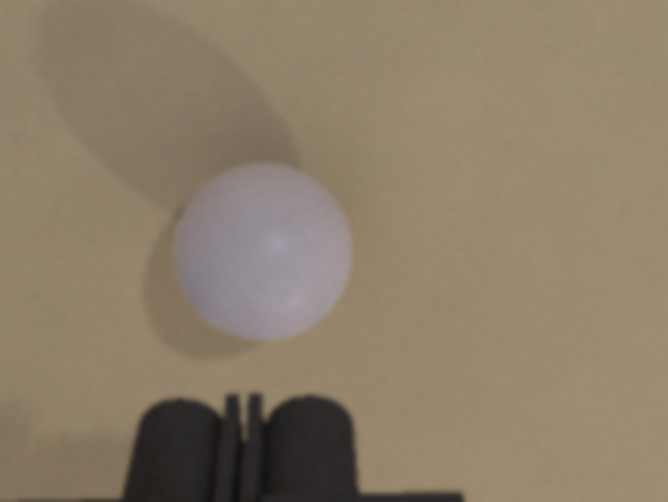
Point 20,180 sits 203 mm from the camera.
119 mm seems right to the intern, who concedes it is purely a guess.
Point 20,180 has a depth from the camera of 203 mm.
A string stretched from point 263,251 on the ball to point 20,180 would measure 71 mm.
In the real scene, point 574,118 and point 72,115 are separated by 115 mm, point to point.
